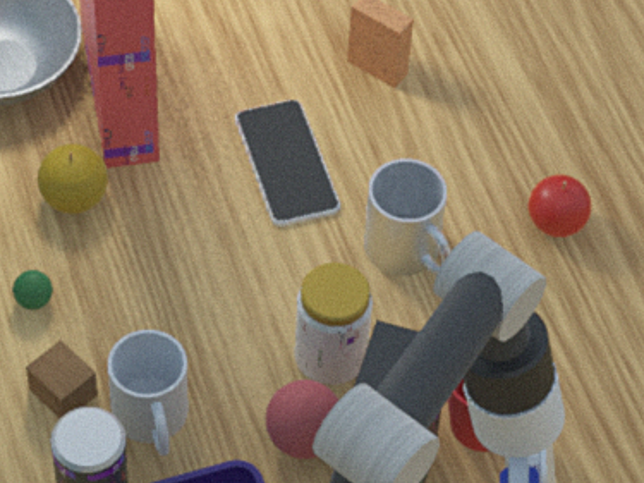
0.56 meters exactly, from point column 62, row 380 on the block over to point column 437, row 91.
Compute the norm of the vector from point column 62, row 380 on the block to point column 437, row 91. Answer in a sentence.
It's 0.56 meters, as stated.
